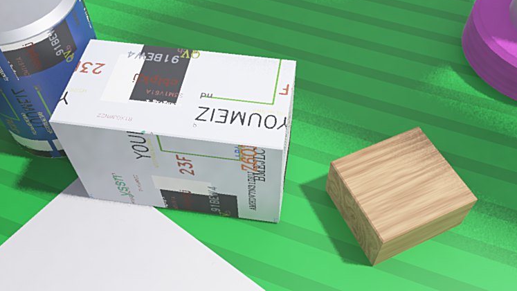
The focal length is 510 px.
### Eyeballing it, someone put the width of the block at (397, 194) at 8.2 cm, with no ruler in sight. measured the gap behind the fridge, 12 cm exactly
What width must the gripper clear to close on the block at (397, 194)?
7 cm

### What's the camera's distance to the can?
26.1 cm

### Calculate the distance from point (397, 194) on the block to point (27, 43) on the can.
21.4 cm

